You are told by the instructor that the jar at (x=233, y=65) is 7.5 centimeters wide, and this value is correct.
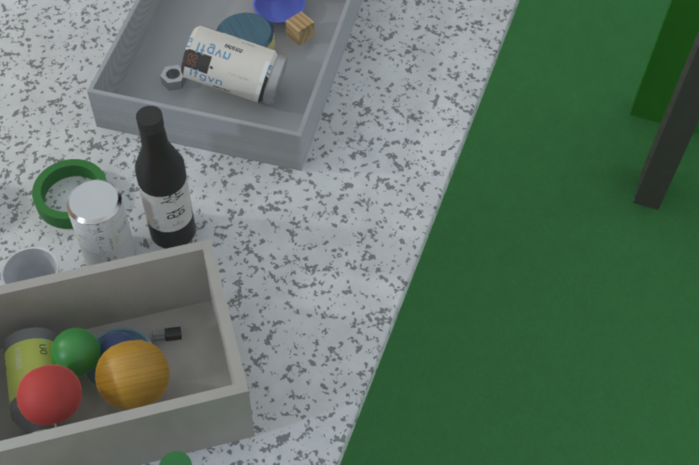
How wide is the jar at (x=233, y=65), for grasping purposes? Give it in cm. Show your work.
Actual span = 7.5 cm, as given
So the width is 7.5 cm.
